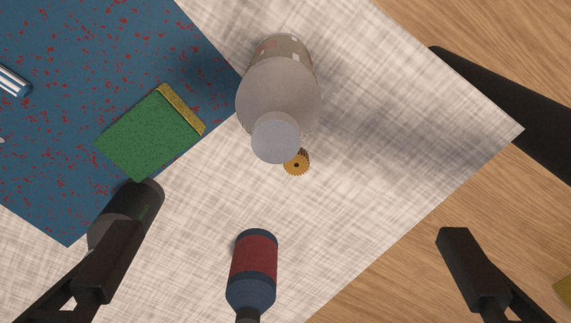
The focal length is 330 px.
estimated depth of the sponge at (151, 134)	379 mm
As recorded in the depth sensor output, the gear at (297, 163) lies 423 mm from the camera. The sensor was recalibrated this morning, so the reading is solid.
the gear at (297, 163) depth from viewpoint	423 mm
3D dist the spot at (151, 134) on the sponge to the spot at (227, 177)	116 mm
